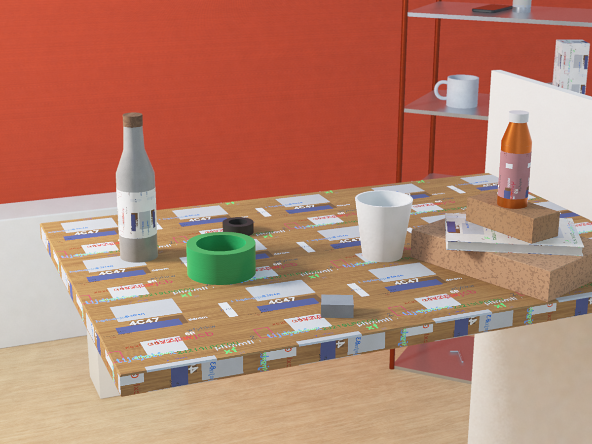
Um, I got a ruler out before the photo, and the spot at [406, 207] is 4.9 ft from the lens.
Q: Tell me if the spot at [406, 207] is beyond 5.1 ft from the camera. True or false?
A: false
